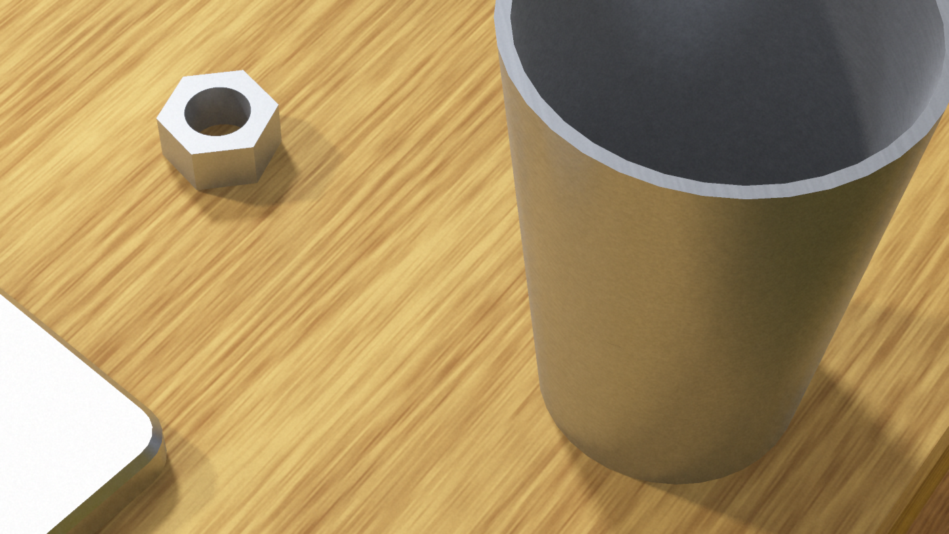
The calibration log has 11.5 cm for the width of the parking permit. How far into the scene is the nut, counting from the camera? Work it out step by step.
Actual size ≈ 2.9 cm
Edges: (160, 137), (279, 123)
Size in the image = √((279 - 160)² + (137 - 123)²) = 120 px
Focal length ≈ 1920 px
Distance from the camera = focal length · actual size / size in the image = 1920 · 2.9 / 120 = 46.4 cm
